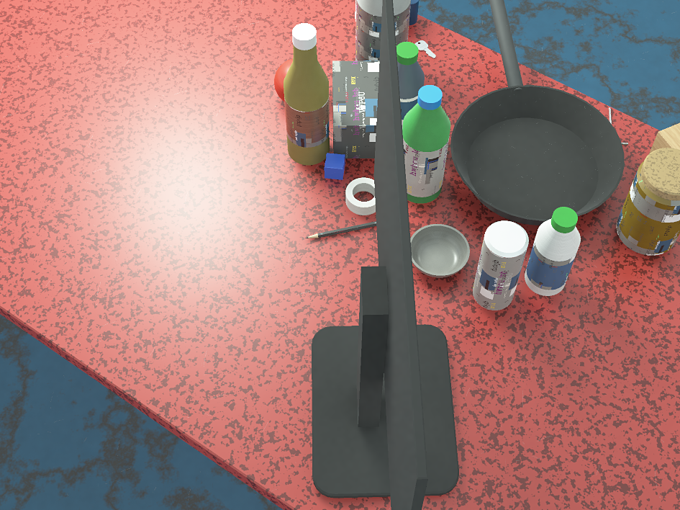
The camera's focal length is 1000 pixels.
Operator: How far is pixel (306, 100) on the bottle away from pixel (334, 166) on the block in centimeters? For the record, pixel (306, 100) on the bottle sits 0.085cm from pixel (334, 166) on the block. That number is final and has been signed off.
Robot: That 0.085cm doesn't fit this picture. I'd estimate 11.9cm.
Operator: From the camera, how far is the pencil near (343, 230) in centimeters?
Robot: around 134.9cm
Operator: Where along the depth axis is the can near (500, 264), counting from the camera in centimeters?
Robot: around 119.5cm
